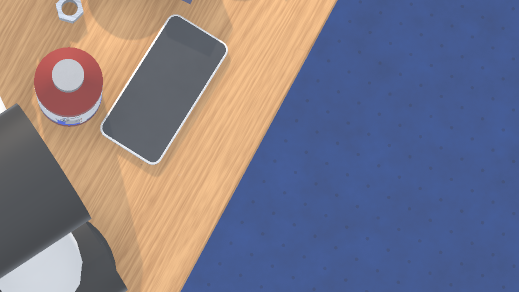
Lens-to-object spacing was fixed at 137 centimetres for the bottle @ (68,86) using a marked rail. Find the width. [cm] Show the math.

Distance ≈ 137.0 cm (as stated)
Edge pixels: (34, 87), (102, 87)
Apparent size = 102 - 34 = 68 px
Focal length ≈ 1440 px
True size = distance × apparent size / focal length = 137.0 × 68 / 1440 = 6.5 cm
